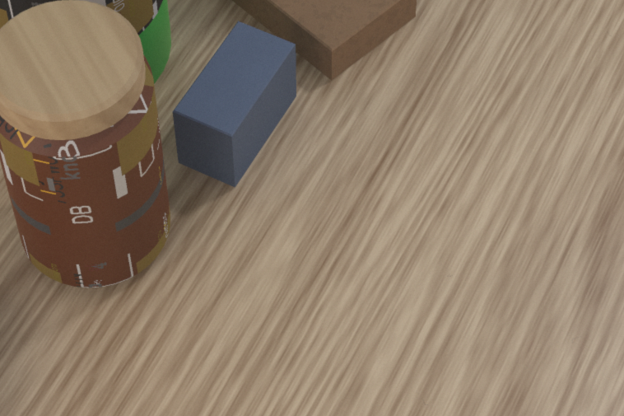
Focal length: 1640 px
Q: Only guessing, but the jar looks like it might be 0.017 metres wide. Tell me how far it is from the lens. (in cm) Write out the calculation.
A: True span ≈ 6.2 cm
Edge pixels: (1, 164), (158, 122)
Span in pixels = √((158 - 1)² + (164 - 122)²) = 163 px
Depth = focal length · true span / span in pixels = 1640 · 6.2 / 163 = 62.4 cm
